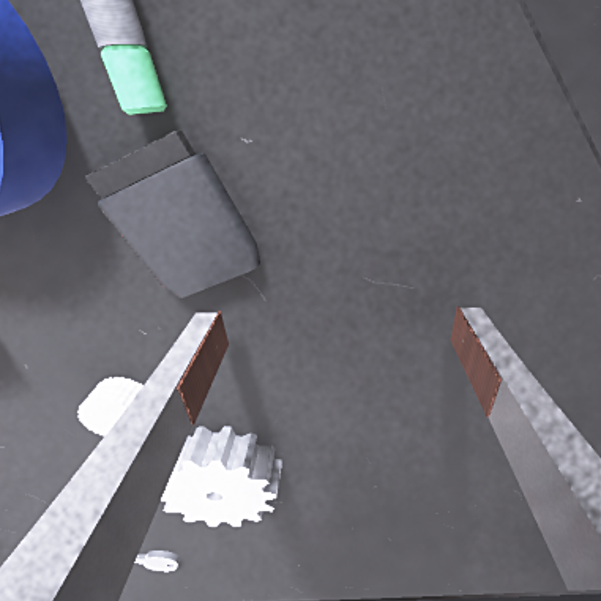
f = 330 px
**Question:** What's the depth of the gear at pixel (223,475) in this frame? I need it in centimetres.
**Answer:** 14.2 cm

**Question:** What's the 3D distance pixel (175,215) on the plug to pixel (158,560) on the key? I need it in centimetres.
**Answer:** 23 cm

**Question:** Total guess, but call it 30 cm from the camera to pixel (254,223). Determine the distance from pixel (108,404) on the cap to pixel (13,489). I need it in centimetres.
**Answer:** 11.1 cm

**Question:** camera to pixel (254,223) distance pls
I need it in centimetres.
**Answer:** 10.1 cm

